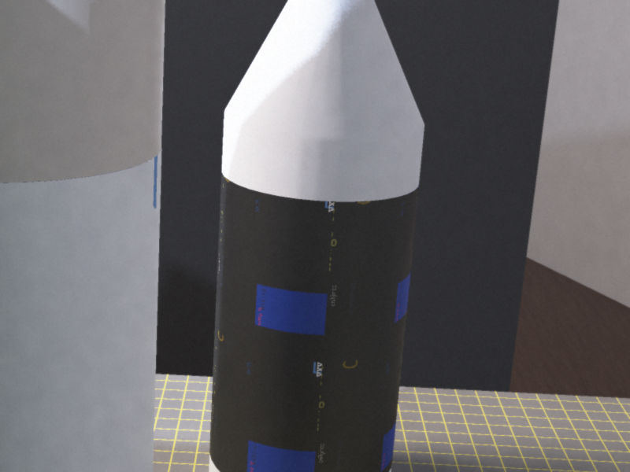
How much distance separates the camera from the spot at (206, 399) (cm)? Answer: 48 centimeters
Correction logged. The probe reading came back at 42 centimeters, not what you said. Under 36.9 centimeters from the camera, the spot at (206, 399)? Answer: No
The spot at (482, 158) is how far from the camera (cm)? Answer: 70.2 centimeters
